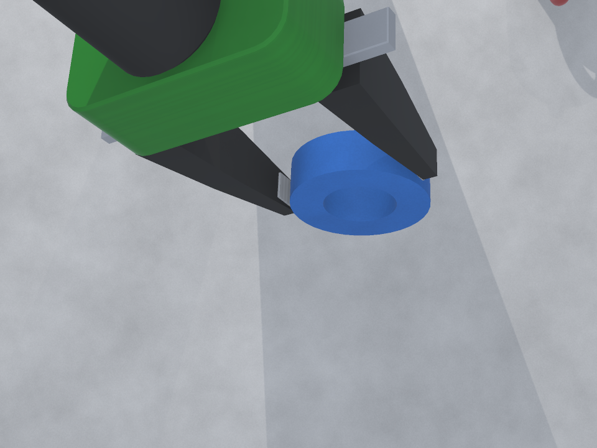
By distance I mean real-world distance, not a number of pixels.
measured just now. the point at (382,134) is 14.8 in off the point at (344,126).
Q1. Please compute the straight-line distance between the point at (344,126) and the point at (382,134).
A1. 14.8 in

